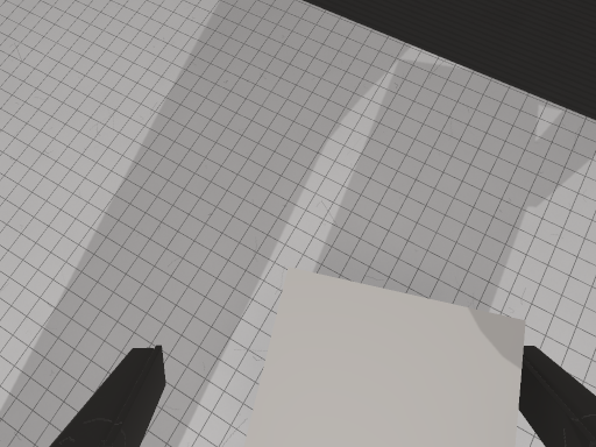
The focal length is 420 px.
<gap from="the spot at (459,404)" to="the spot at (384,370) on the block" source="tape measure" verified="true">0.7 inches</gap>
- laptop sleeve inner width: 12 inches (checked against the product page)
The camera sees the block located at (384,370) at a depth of 3.8 inches.
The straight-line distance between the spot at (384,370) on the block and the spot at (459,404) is 0.7 inches.
